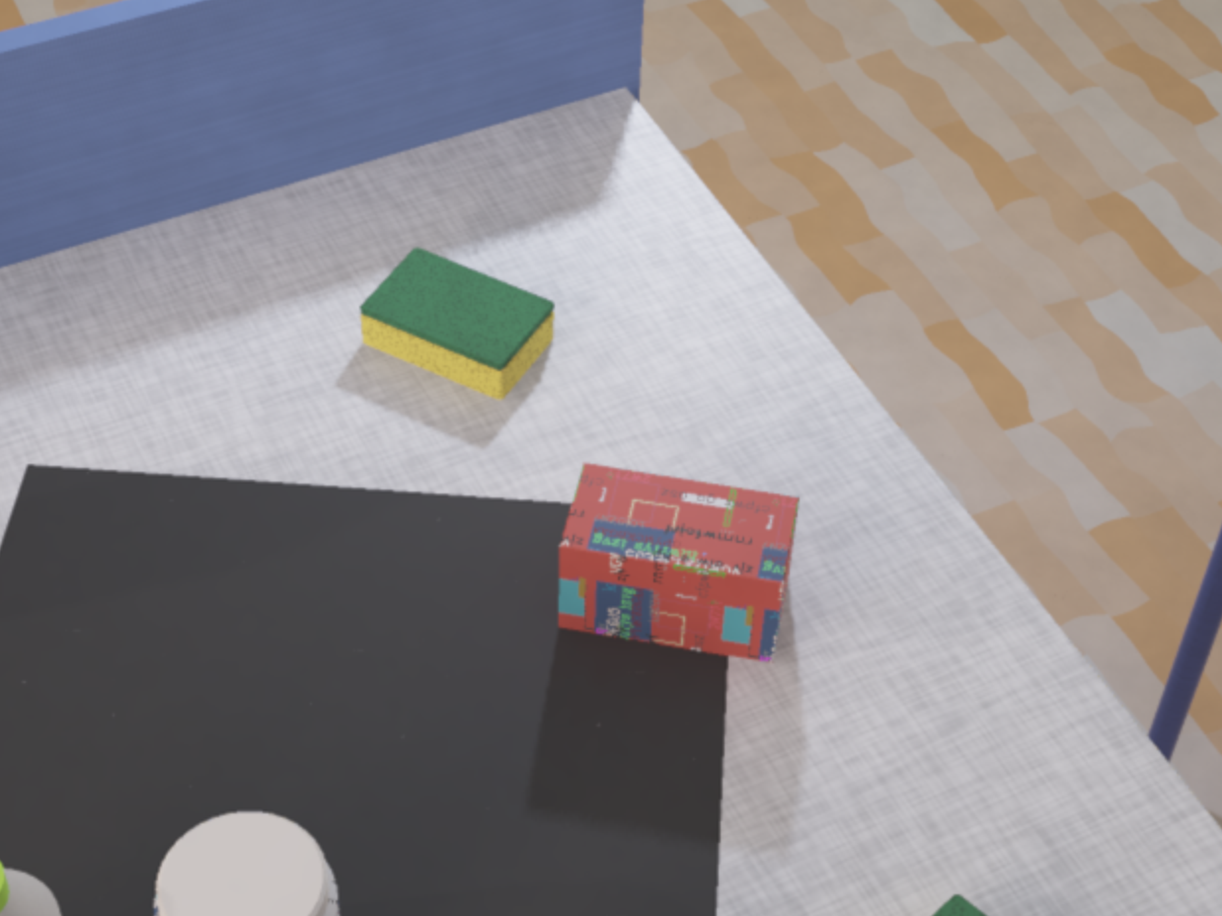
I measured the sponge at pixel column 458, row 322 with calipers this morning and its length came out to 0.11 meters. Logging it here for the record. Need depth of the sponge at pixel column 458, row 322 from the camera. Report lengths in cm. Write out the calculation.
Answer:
Actual size ~ 11.0 cm (your figure)
Edge pixels: (376, 288), (538, 356)
Size in the image = sqrt((538 - 376)**2 + (356 - 288)**2) = 176 px
Focal length ~ 2230 px
Depth = focal length * actual size / size in the image = 2230 * 11.0 / 176 = 139.4 cm
